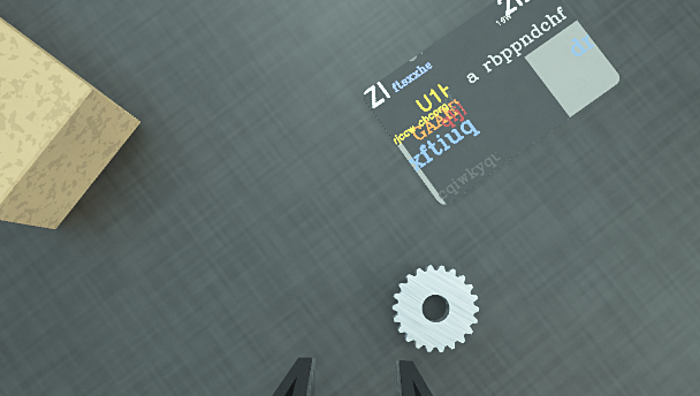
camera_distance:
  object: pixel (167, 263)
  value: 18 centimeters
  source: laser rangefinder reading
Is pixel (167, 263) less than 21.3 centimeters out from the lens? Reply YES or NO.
YES
